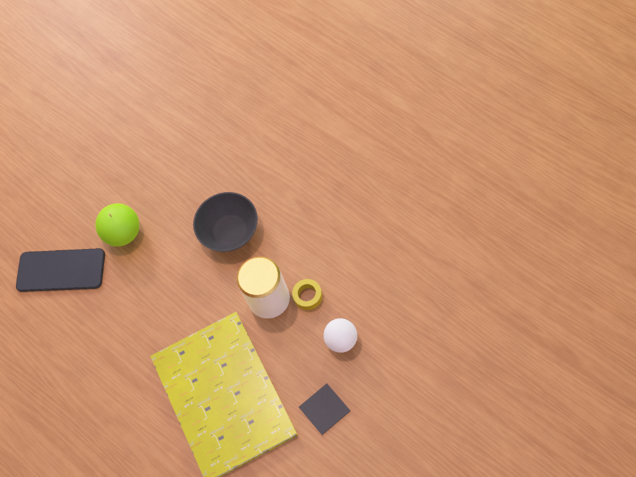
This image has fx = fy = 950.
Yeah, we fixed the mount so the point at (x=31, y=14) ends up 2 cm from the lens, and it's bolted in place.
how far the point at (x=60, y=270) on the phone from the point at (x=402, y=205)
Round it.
Approx. 0.6m
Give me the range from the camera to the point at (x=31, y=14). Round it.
2 cm can't be right. It looks like about 2m.
